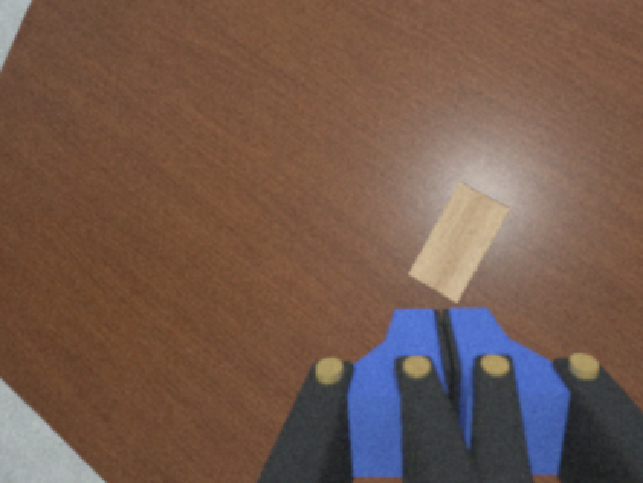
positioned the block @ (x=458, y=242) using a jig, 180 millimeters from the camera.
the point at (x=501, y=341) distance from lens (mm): 67
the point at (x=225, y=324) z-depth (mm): 264
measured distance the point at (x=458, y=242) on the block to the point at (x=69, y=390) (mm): 281
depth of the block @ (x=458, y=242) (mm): 180
